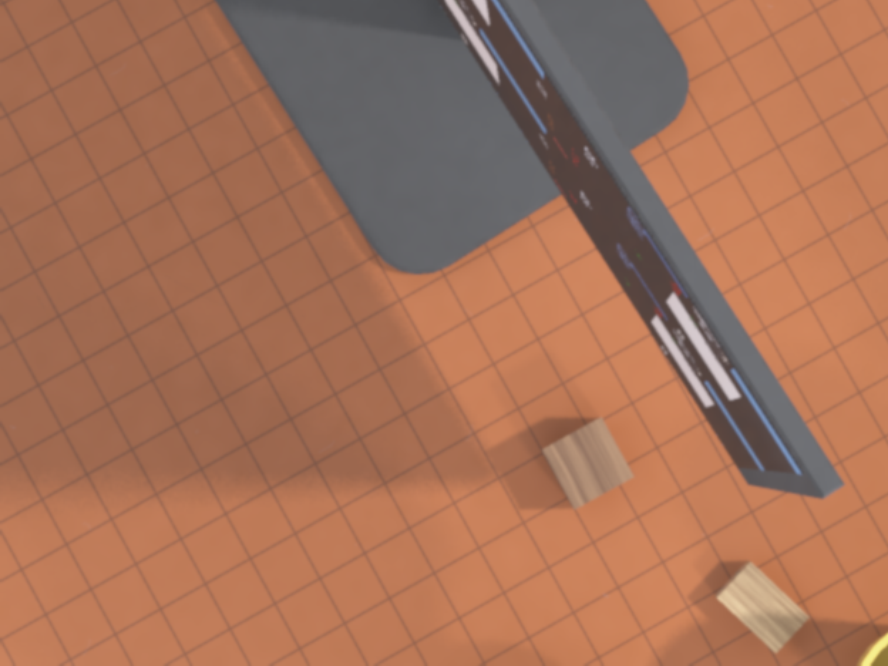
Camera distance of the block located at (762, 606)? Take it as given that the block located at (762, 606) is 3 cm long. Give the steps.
True size ~ 3.0 cm (from the question)
Opposite edges: (731, 577), (791, 634)
Size in pixels = sqrt((791 - 731)**2 + (634 - 577)**2) = 83 px
Focal length ~ 2770 px
Depth = focal length * true size / size in pixels = 2770 * 3.0 / 83 = 100.1 cm
